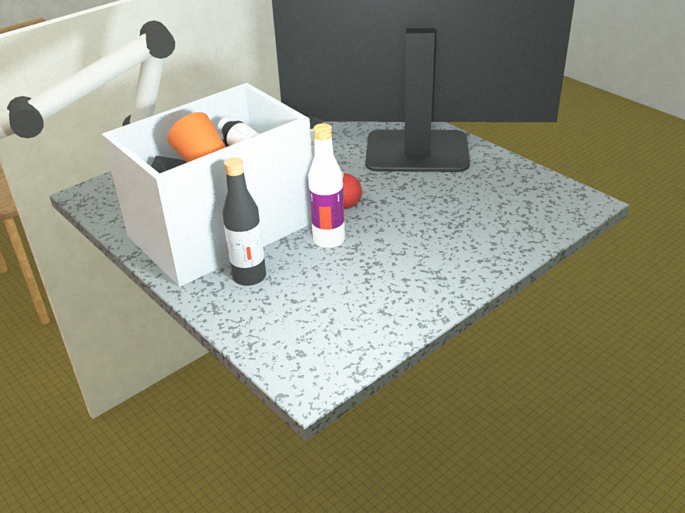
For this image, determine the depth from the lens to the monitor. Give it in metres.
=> Around 1.54 m
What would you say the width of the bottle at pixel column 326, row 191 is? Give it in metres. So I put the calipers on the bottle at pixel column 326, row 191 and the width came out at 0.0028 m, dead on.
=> 0.0028 m can't be right. It looks like about 0.06 m.
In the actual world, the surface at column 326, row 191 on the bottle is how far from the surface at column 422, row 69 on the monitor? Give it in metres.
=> Around 0.37 m
